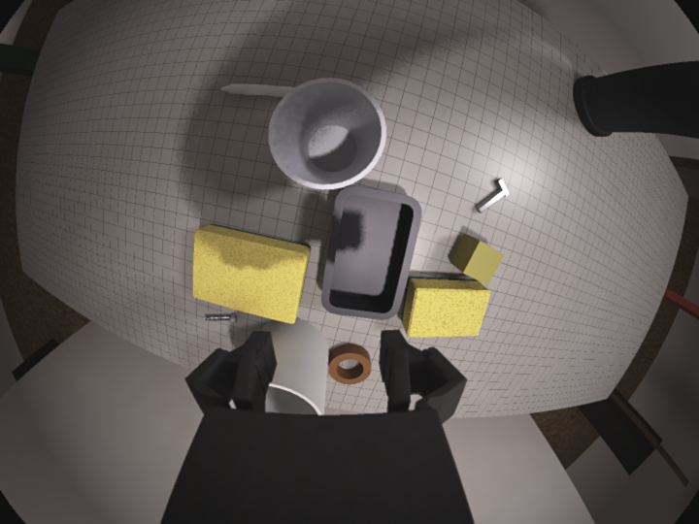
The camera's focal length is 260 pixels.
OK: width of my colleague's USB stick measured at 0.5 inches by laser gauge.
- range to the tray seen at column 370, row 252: 10.3 inches
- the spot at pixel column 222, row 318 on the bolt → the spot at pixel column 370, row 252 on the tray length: 7.4 inches
